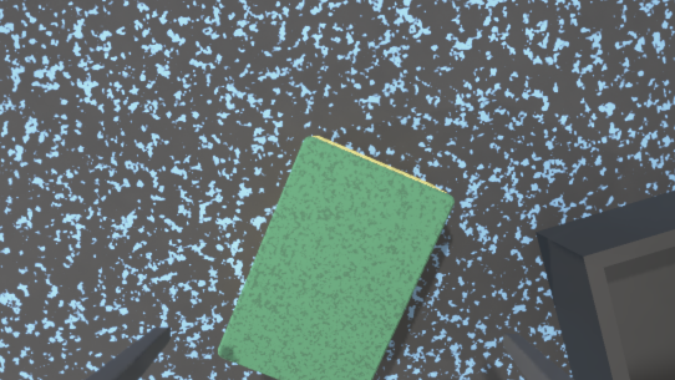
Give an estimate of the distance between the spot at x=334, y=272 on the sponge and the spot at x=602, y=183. My estimate is 15cm.
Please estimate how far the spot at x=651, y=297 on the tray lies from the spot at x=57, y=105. That's roughly 32cm.
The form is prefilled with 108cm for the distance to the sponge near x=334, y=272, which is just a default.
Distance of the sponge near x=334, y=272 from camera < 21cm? yes
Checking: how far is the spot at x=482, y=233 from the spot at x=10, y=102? roughly 25cm
